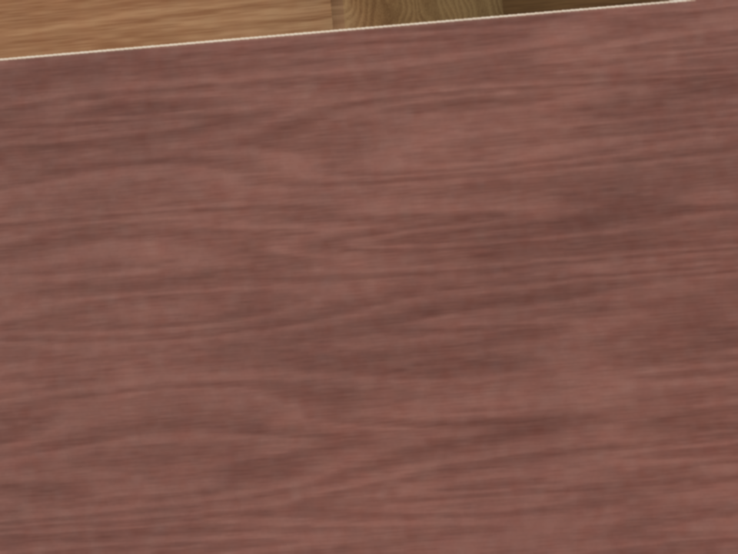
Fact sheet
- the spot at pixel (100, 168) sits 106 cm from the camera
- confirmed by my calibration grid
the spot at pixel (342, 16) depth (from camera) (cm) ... 160
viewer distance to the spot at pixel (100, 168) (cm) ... 106
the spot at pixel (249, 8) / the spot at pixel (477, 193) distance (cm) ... 55
